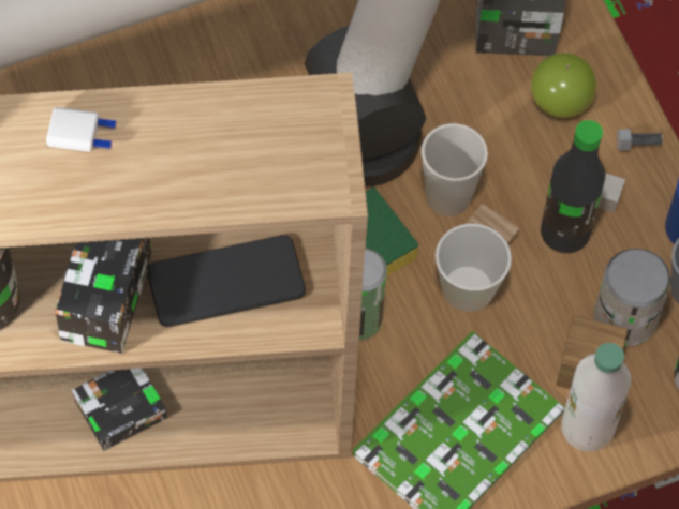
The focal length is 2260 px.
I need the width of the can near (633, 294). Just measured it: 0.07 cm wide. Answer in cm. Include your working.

0.07 cm can't be right, so I'll go by the picture.
Distance ≈ 251.5 cm
Edge pixels: (601, 286), (662, 306)
Size in the image = √((662 − 601)² + (306 − 286)²) = 64 px
Actual size = distance × size in the image ÷ focal length = 251.5 × 64 ÷ 2260 = 7.1 cm
